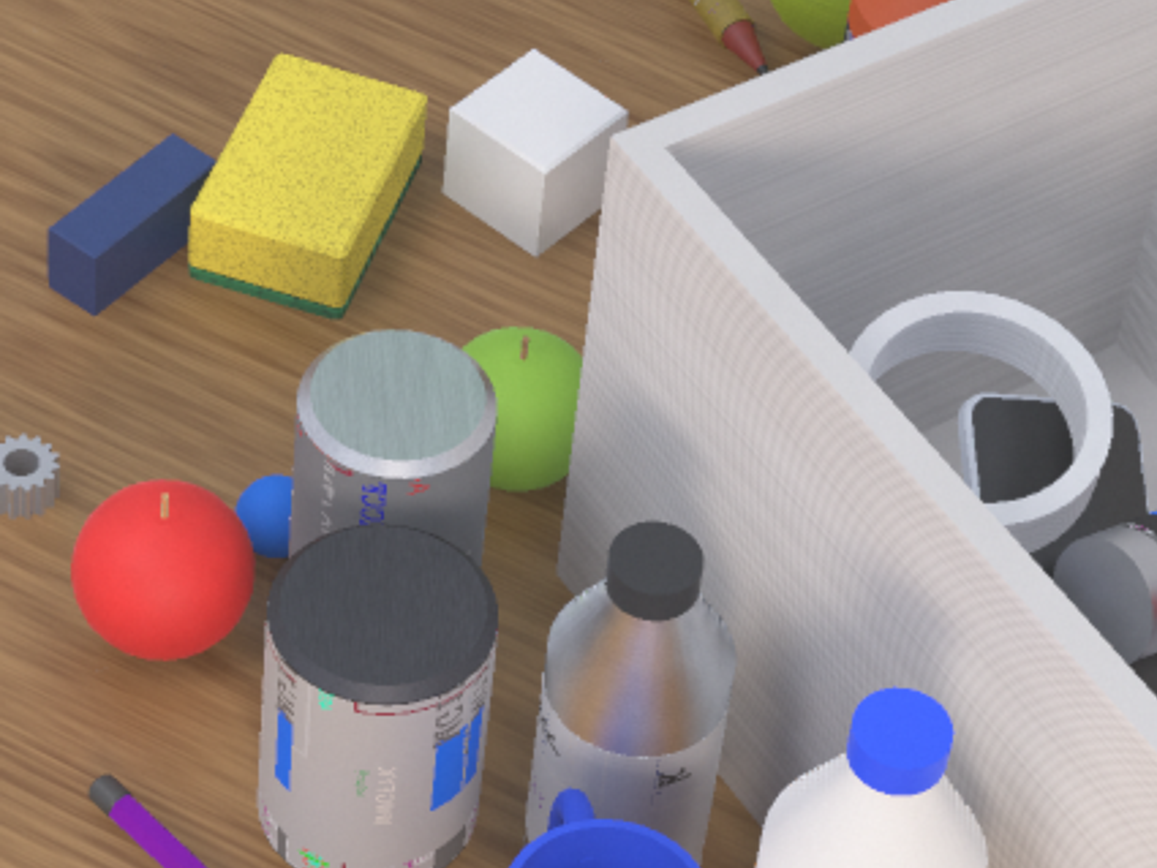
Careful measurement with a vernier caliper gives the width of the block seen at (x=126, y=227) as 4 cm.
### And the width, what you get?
The answer is 4 cm.

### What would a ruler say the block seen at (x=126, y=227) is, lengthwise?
9 cm end to end.

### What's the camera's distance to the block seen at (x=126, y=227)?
The camera is 177 cm from the block seen at (x=126, y=227).

